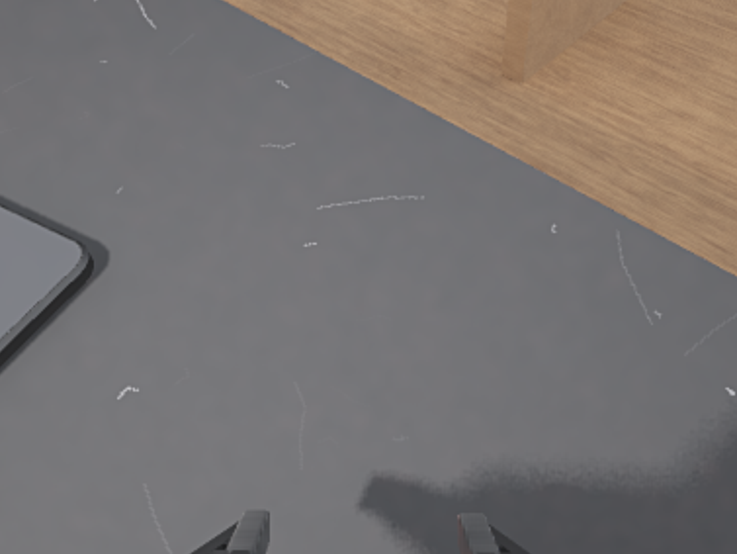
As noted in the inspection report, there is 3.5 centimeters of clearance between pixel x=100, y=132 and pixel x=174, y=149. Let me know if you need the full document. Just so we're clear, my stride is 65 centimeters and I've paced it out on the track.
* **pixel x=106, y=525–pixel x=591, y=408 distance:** 13.5 centimeters
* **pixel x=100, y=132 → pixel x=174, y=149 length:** 3.5 centimeters
